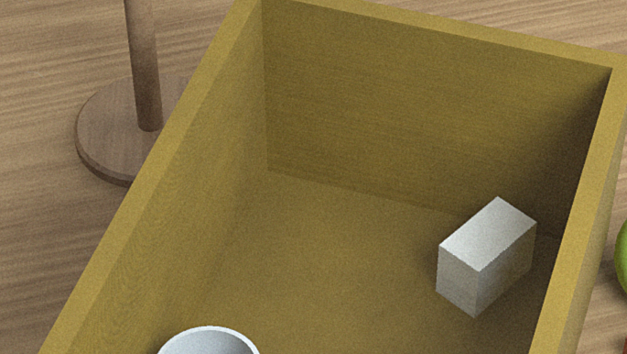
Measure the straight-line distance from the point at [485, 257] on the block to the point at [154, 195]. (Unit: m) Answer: That's roughly 0.239 m.
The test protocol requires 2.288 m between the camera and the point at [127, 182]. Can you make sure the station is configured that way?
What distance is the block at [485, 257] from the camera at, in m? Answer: Around 1.068 m.
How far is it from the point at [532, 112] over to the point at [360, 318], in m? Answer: They're about 0.178 m apart.
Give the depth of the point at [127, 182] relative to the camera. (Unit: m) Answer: Its depth is about 1.173 m.
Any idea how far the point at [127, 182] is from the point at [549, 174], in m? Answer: Roughly 0.3 m in a straight line.
